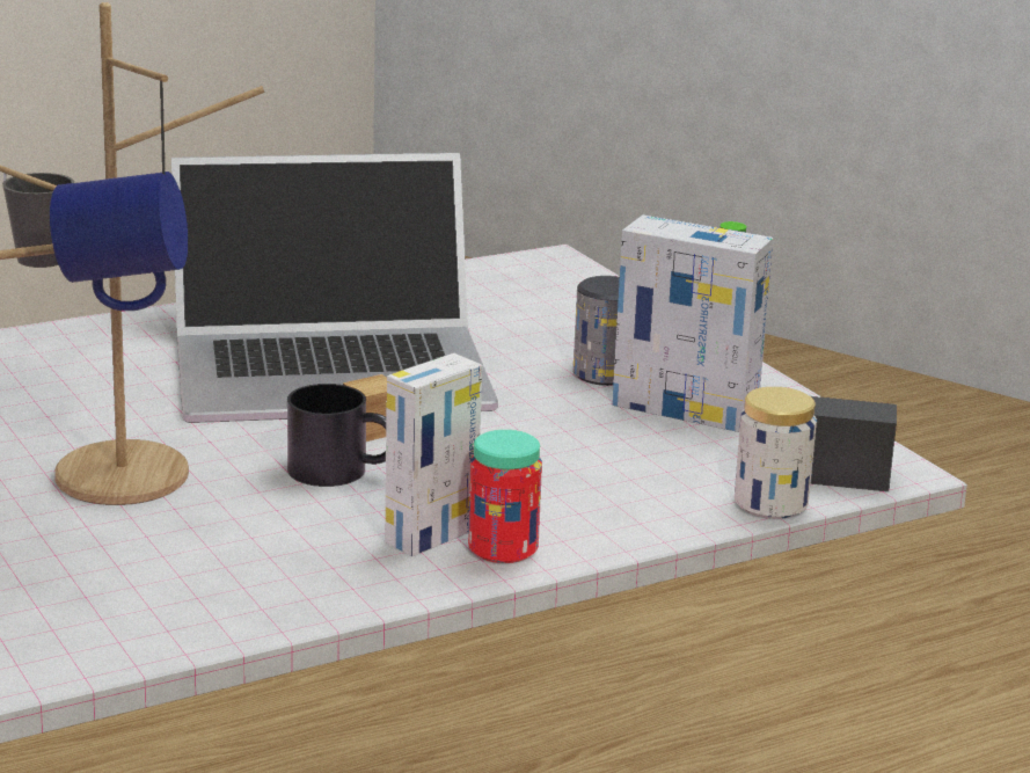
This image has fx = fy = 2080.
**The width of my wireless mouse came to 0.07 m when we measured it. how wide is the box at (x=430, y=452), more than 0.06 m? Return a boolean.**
true

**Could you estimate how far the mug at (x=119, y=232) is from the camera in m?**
1.86 m

